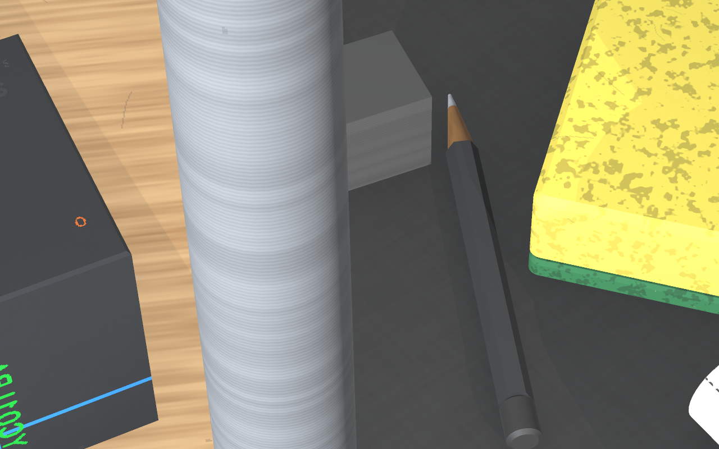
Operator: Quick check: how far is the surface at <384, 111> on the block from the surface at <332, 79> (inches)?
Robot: 11.3in
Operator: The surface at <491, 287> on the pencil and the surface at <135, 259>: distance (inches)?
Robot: 3.5in
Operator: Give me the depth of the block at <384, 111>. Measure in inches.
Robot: 20.4in
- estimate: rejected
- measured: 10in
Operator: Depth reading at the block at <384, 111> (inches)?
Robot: 10in
